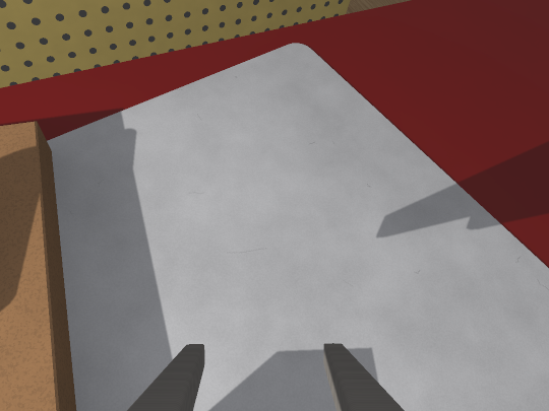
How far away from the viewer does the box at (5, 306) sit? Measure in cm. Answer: 15.4
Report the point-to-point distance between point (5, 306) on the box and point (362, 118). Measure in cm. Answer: 22.6
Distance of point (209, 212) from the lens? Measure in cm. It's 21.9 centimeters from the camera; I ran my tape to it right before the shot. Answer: 21.9
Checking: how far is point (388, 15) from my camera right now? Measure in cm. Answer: 34.4
